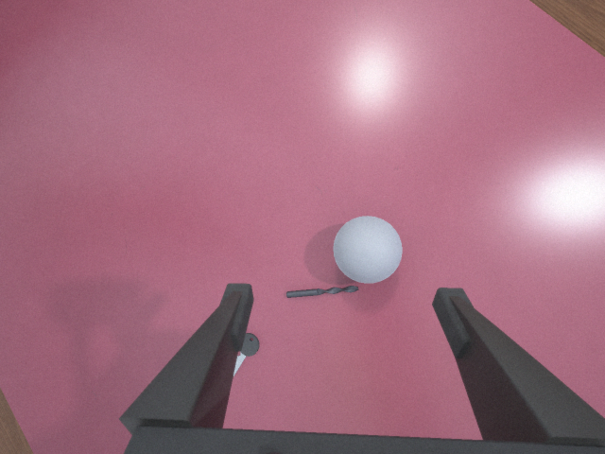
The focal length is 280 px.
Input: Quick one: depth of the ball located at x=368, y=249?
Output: 21 centimeters.
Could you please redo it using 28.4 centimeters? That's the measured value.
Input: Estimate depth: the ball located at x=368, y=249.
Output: The camera is 28.4 centimeters from the ball located at x=368, y=249.
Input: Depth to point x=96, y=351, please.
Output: The depth is 44.9 centimeters.
